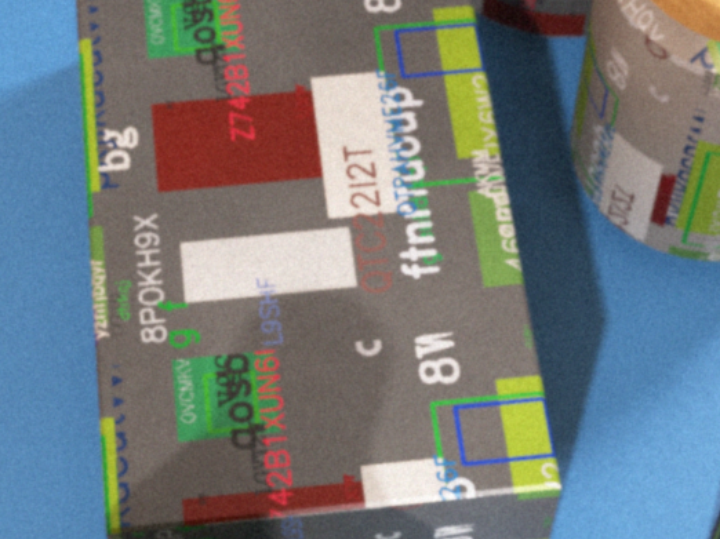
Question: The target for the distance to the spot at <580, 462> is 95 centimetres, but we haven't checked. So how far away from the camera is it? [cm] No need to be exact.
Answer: 48

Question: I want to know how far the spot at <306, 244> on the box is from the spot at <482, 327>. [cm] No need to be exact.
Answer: 4

